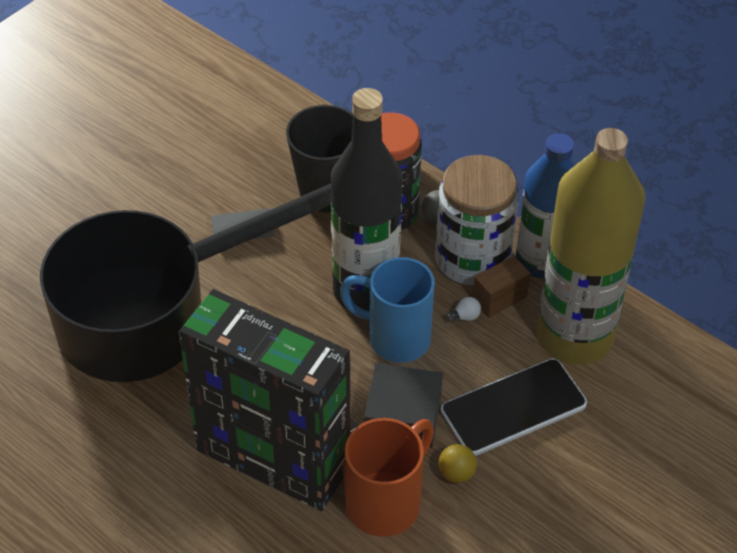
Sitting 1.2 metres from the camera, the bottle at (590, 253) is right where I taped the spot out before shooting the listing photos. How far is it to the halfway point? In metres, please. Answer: That comes to 0.6 metres.
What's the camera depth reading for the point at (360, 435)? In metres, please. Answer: The camera is 1.19 metres from the point at (360, 435).
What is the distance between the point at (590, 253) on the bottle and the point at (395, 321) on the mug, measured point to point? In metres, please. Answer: 0.18 metres
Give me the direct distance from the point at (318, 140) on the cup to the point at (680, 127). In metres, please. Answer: 0.92 metres
